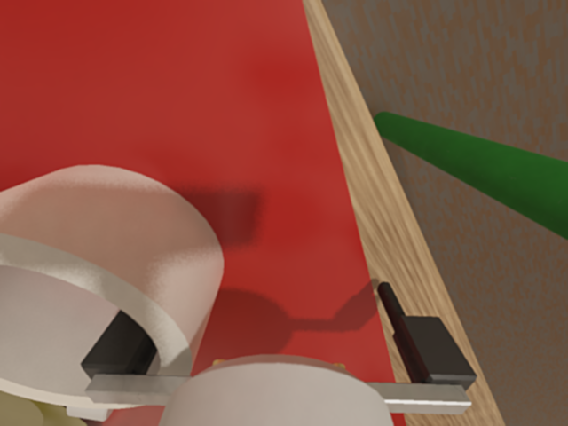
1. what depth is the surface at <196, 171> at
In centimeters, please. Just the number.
9.8
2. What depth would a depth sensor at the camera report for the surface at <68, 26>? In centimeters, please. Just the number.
7.4
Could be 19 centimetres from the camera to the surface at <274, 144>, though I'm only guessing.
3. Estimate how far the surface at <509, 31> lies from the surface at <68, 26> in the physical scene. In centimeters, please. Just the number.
125
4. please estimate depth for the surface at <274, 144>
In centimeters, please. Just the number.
9.2
